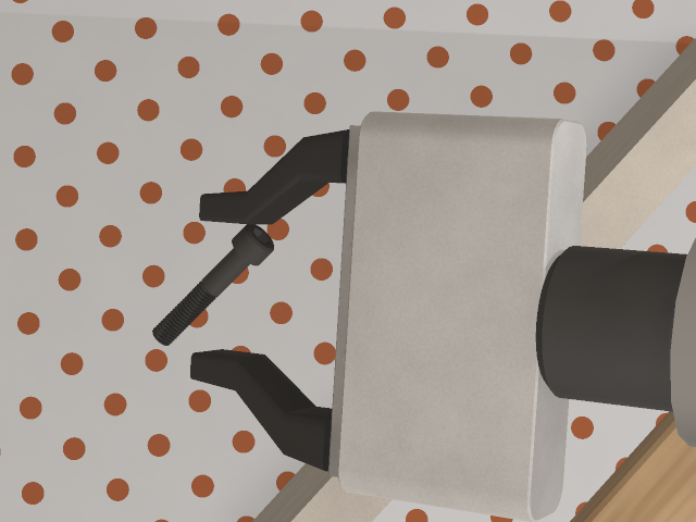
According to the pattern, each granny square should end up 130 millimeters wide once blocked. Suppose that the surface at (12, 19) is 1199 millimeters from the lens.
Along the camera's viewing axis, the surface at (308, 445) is 431 millimeters out.
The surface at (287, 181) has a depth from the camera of 434 millimeters.
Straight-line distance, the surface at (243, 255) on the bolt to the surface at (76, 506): 766 millimeters.
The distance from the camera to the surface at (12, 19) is 1199 millimeters.
